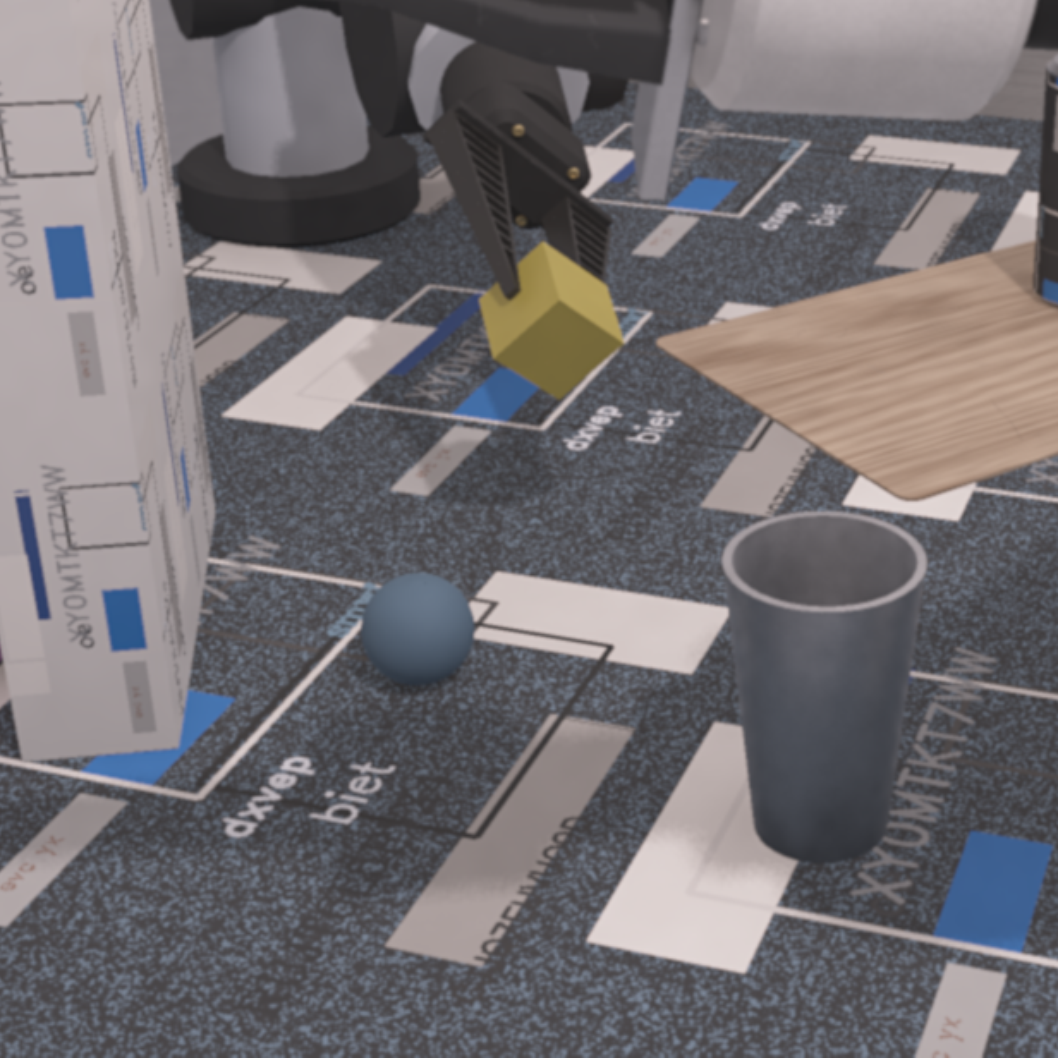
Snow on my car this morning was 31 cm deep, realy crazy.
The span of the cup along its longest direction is 12 cm.
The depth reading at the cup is 66 cm.
